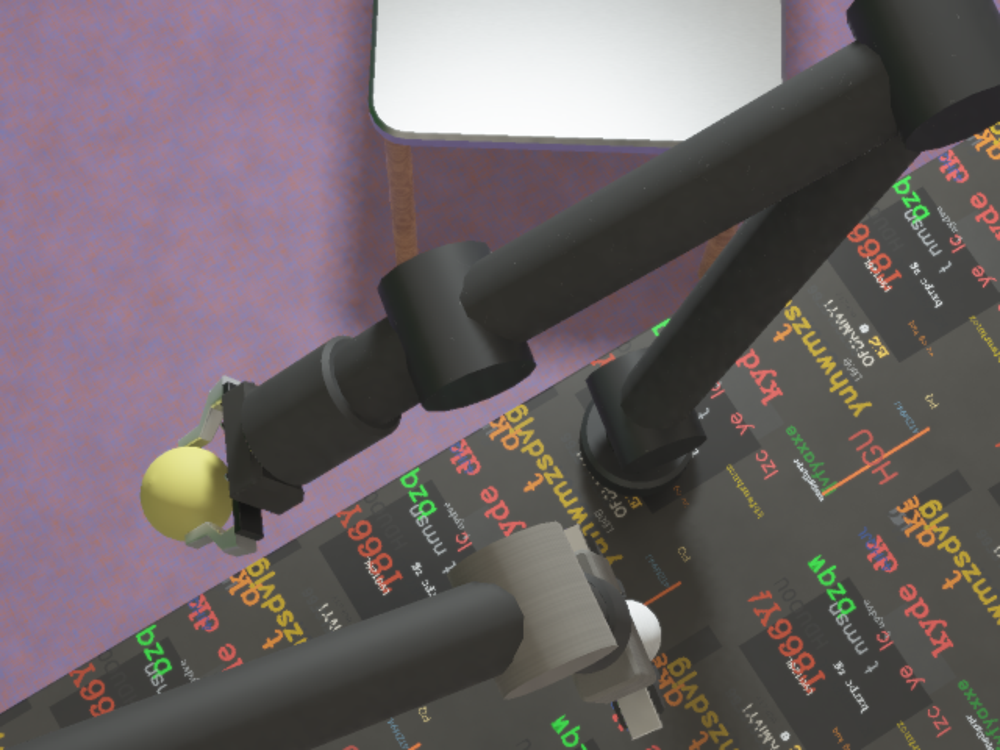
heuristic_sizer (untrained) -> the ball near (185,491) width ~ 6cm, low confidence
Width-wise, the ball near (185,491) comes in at 5.1cm.
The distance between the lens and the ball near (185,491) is 119.5cm.
